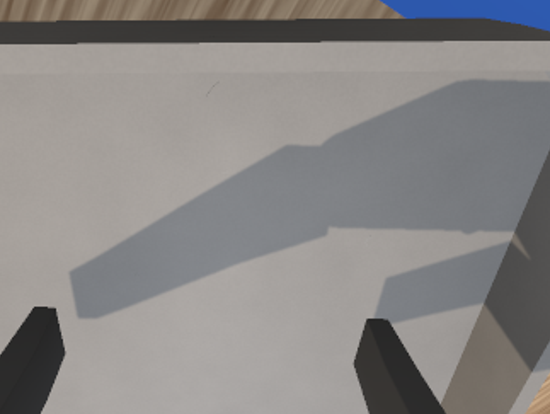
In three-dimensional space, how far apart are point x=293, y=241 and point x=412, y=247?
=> 3.6 cm
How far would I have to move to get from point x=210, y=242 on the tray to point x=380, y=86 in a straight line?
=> 6.2 cm
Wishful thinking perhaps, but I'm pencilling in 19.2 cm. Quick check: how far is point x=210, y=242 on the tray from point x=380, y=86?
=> 6.2 cm
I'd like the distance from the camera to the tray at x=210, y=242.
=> 12.5 cm
